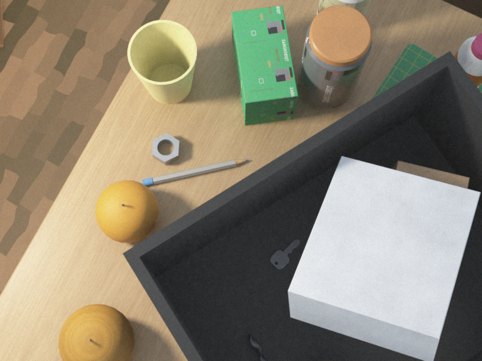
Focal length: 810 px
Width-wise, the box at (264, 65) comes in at 6.5 centimeters.
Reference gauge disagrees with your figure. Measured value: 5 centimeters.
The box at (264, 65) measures 5 centimeters across.
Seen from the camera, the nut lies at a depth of 76.9 centimeters.
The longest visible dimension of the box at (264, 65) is 10.7 centimeters.
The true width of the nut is 2.8 centimeters.
